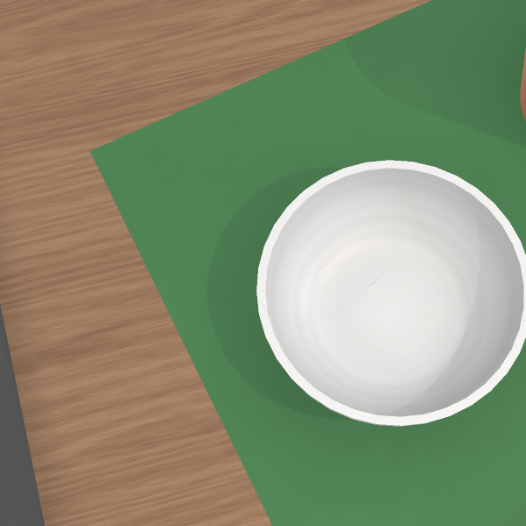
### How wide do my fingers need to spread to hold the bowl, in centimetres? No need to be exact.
9 cm

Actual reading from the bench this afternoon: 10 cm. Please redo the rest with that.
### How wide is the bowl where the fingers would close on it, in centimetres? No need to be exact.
10 cm

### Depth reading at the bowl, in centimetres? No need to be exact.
49 cm

